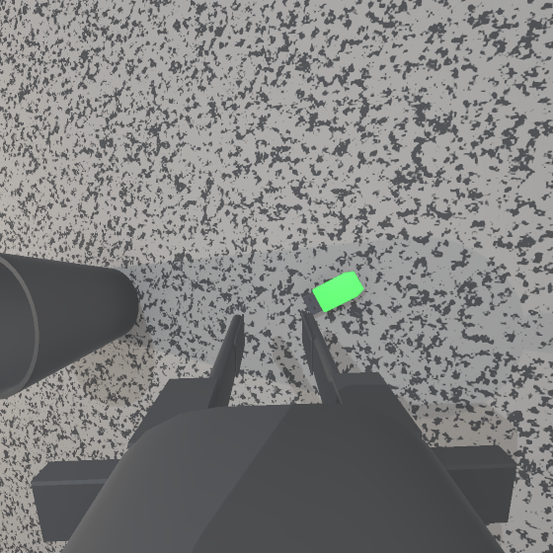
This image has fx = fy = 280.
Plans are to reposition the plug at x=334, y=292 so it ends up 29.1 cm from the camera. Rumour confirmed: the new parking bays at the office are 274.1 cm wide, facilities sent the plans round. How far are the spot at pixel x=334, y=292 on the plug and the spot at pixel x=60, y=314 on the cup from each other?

About 16.7 cm apart.

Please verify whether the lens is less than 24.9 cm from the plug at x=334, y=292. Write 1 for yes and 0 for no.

1

